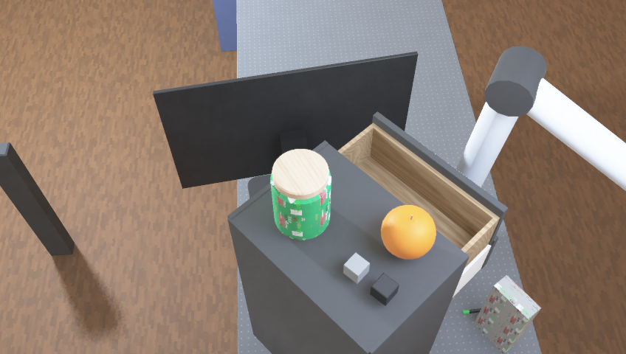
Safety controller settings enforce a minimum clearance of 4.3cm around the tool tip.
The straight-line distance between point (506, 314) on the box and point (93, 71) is 232cm.
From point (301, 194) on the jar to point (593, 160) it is 51cm.
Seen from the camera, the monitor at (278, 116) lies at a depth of 131cm.
